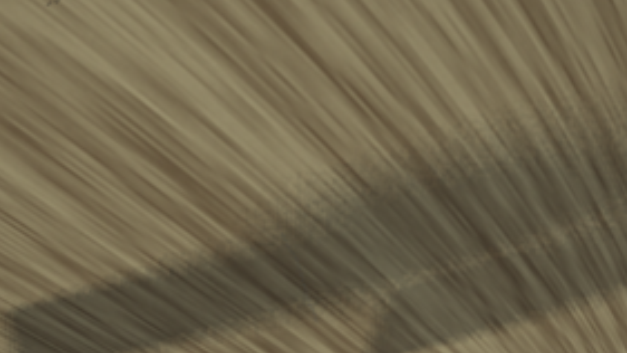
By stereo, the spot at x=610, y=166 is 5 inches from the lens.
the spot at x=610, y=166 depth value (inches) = 5
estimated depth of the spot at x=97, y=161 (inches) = 4
